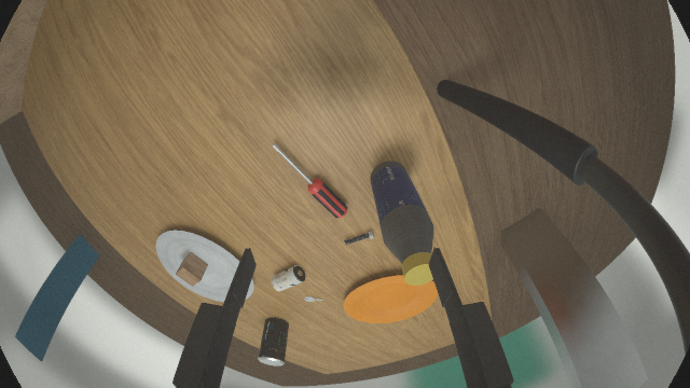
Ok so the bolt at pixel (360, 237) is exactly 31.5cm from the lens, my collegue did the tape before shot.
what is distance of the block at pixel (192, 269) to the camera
That's 32cm.
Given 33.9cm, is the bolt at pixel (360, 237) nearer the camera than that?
yes
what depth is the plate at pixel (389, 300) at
That's 41.8cm.
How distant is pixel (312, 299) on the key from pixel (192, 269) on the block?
Straight line: 22.4cm.
